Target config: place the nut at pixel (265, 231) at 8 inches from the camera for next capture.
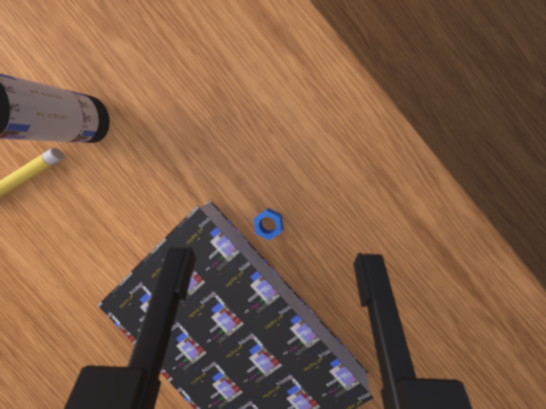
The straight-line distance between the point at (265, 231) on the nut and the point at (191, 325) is 5 inches.
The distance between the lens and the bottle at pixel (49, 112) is 9 inches.
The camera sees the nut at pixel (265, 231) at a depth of 11 inches.
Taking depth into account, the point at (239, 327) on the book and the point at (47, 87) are 11 inches apart.
